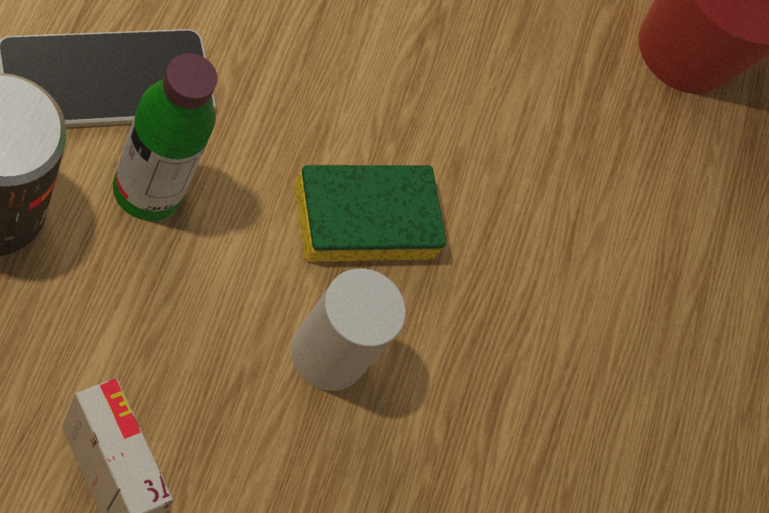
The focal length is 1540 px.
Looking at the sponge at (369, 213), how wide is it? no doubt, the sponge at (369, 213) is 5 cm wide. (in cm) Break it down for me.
True size = 5.0 cm (from the question)
Answer: 5.0 cm
